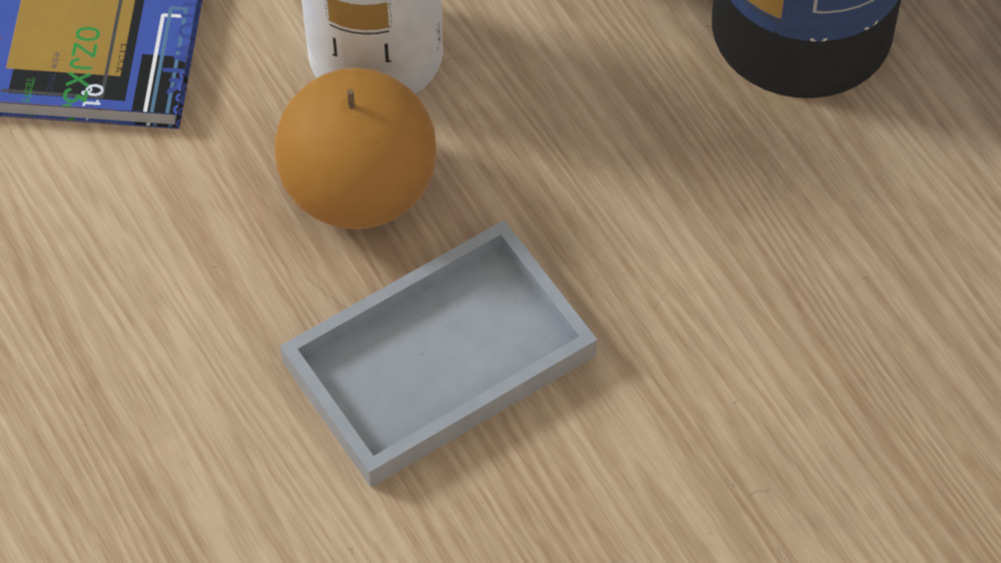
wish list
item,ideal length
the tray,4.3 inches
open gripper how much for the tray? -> 2.6 inches.
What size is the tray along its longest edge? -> 4.1 inches.
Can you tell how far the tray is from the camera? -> 40.5 inches.
